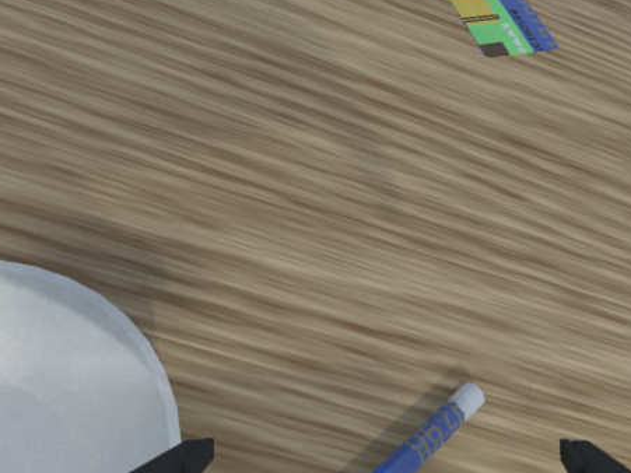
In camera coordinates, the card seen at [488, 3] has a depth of 36.8 cm.
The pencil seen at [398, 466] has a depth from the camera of 22.1 cm.
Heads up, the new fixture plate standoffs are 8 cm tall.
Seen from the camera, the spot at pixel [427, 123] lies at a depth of 31.2 cm.
